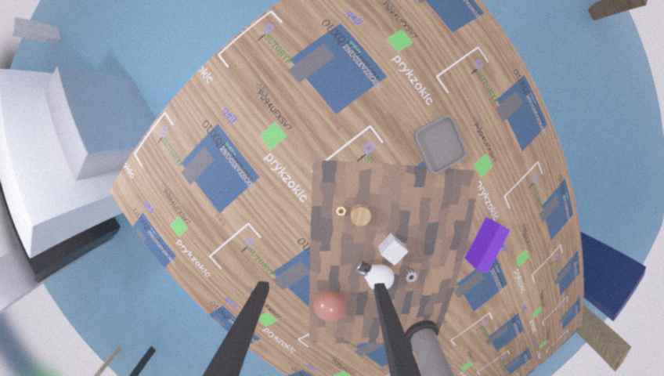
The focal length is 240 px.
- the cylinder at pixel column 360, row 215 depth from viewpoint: 17.3 in.
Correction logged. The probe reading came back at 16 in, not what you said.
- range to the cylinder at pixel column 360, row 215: 16 in.
